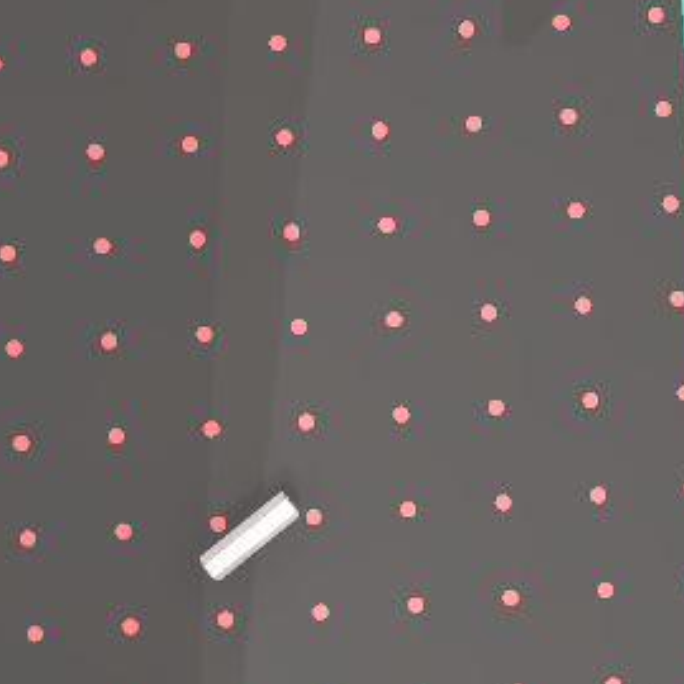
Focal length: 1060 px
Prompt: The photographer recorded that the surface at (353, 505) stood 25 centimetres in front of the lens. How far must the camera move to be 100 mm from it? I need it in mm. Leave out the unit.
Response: 150

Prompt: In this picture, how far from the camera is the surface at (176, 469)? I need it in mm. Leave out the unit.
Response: 246

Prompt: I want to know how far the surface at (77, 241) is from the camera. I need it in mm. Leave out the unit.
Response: 244

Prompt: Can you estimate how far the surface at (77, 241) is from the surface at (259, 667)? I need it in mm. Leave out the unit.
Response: 109

